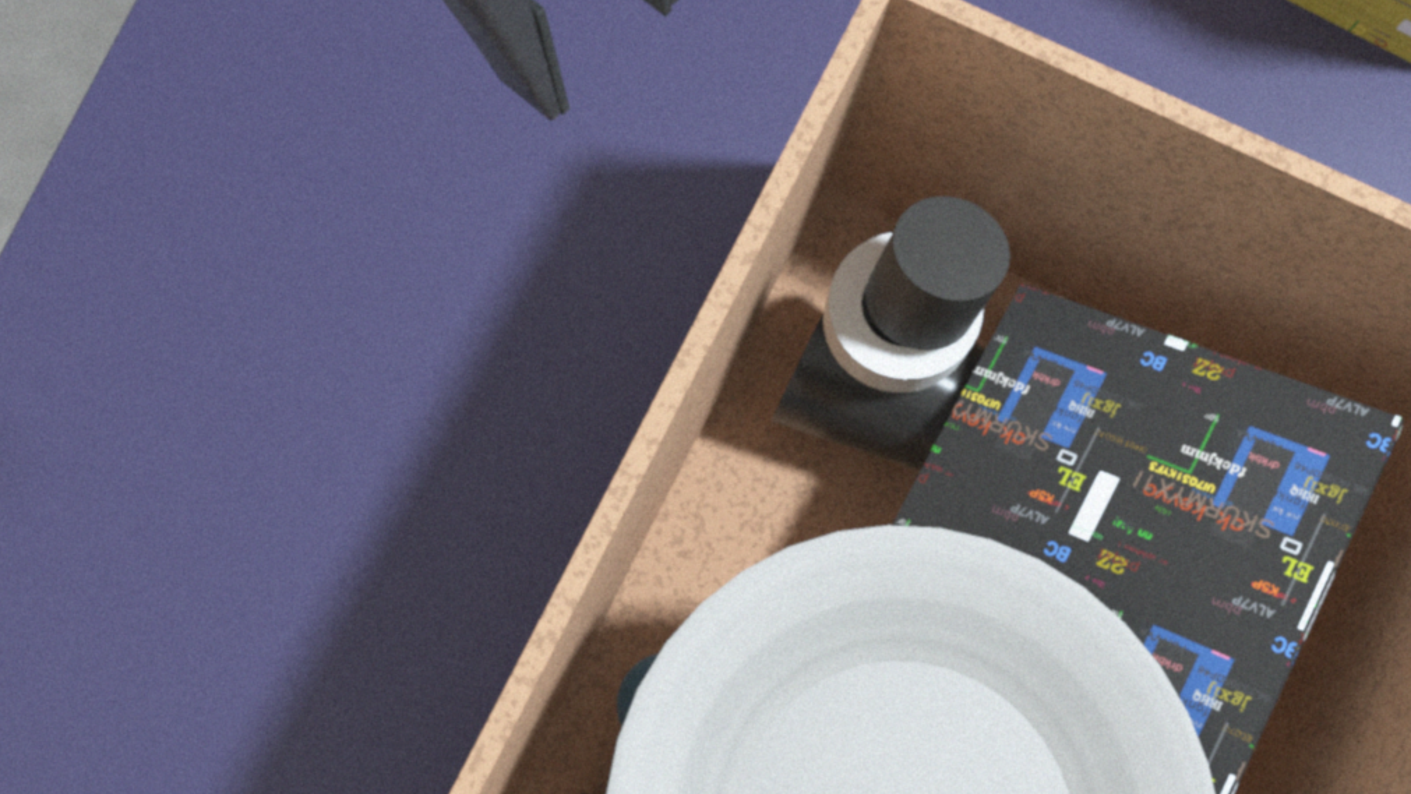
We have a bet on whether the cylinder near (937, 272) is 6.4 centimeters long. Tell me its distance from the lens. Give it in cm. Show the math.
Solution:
True size ~ 5.3 cm
Opposite edges: (901, 344), (973, 205)
Size in pixels = sqrt((973 - 901)**2 + (344 - 205)**2) = 157 px
Focal length ~ 1700 px
Depth = focal length * true size / size in pixels = 1700 * 5.3 / 157 = 57.4 cm
